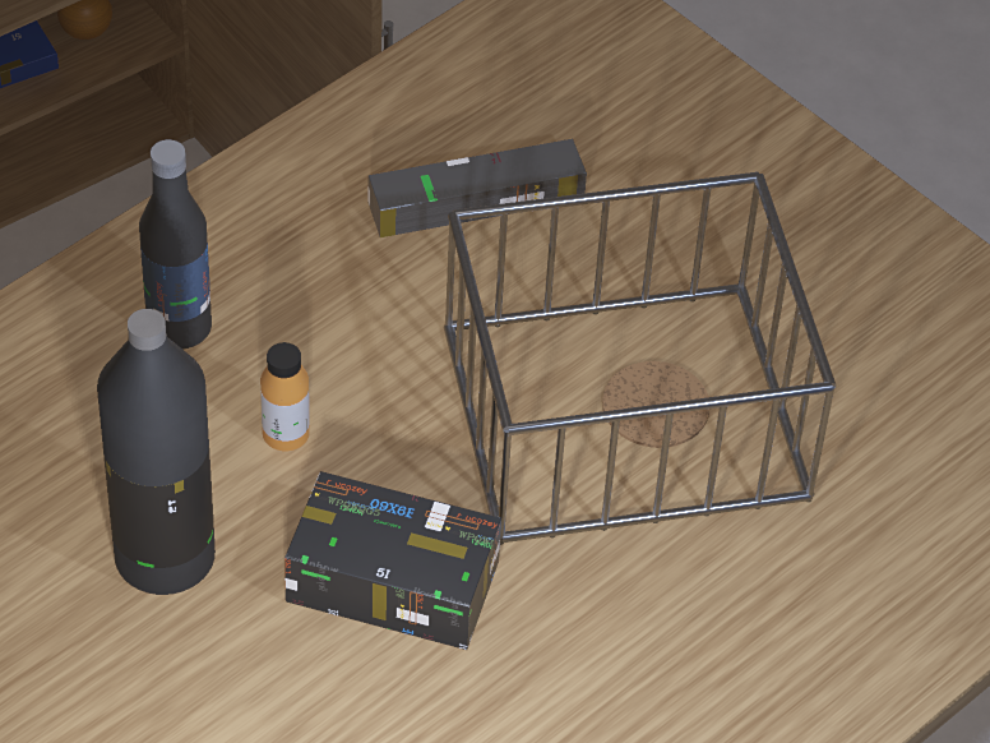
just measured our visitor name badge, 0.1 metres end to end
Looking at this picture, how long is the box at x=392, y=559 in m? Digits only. 0.17
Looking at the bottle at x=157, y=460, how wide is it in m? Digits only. 0.09
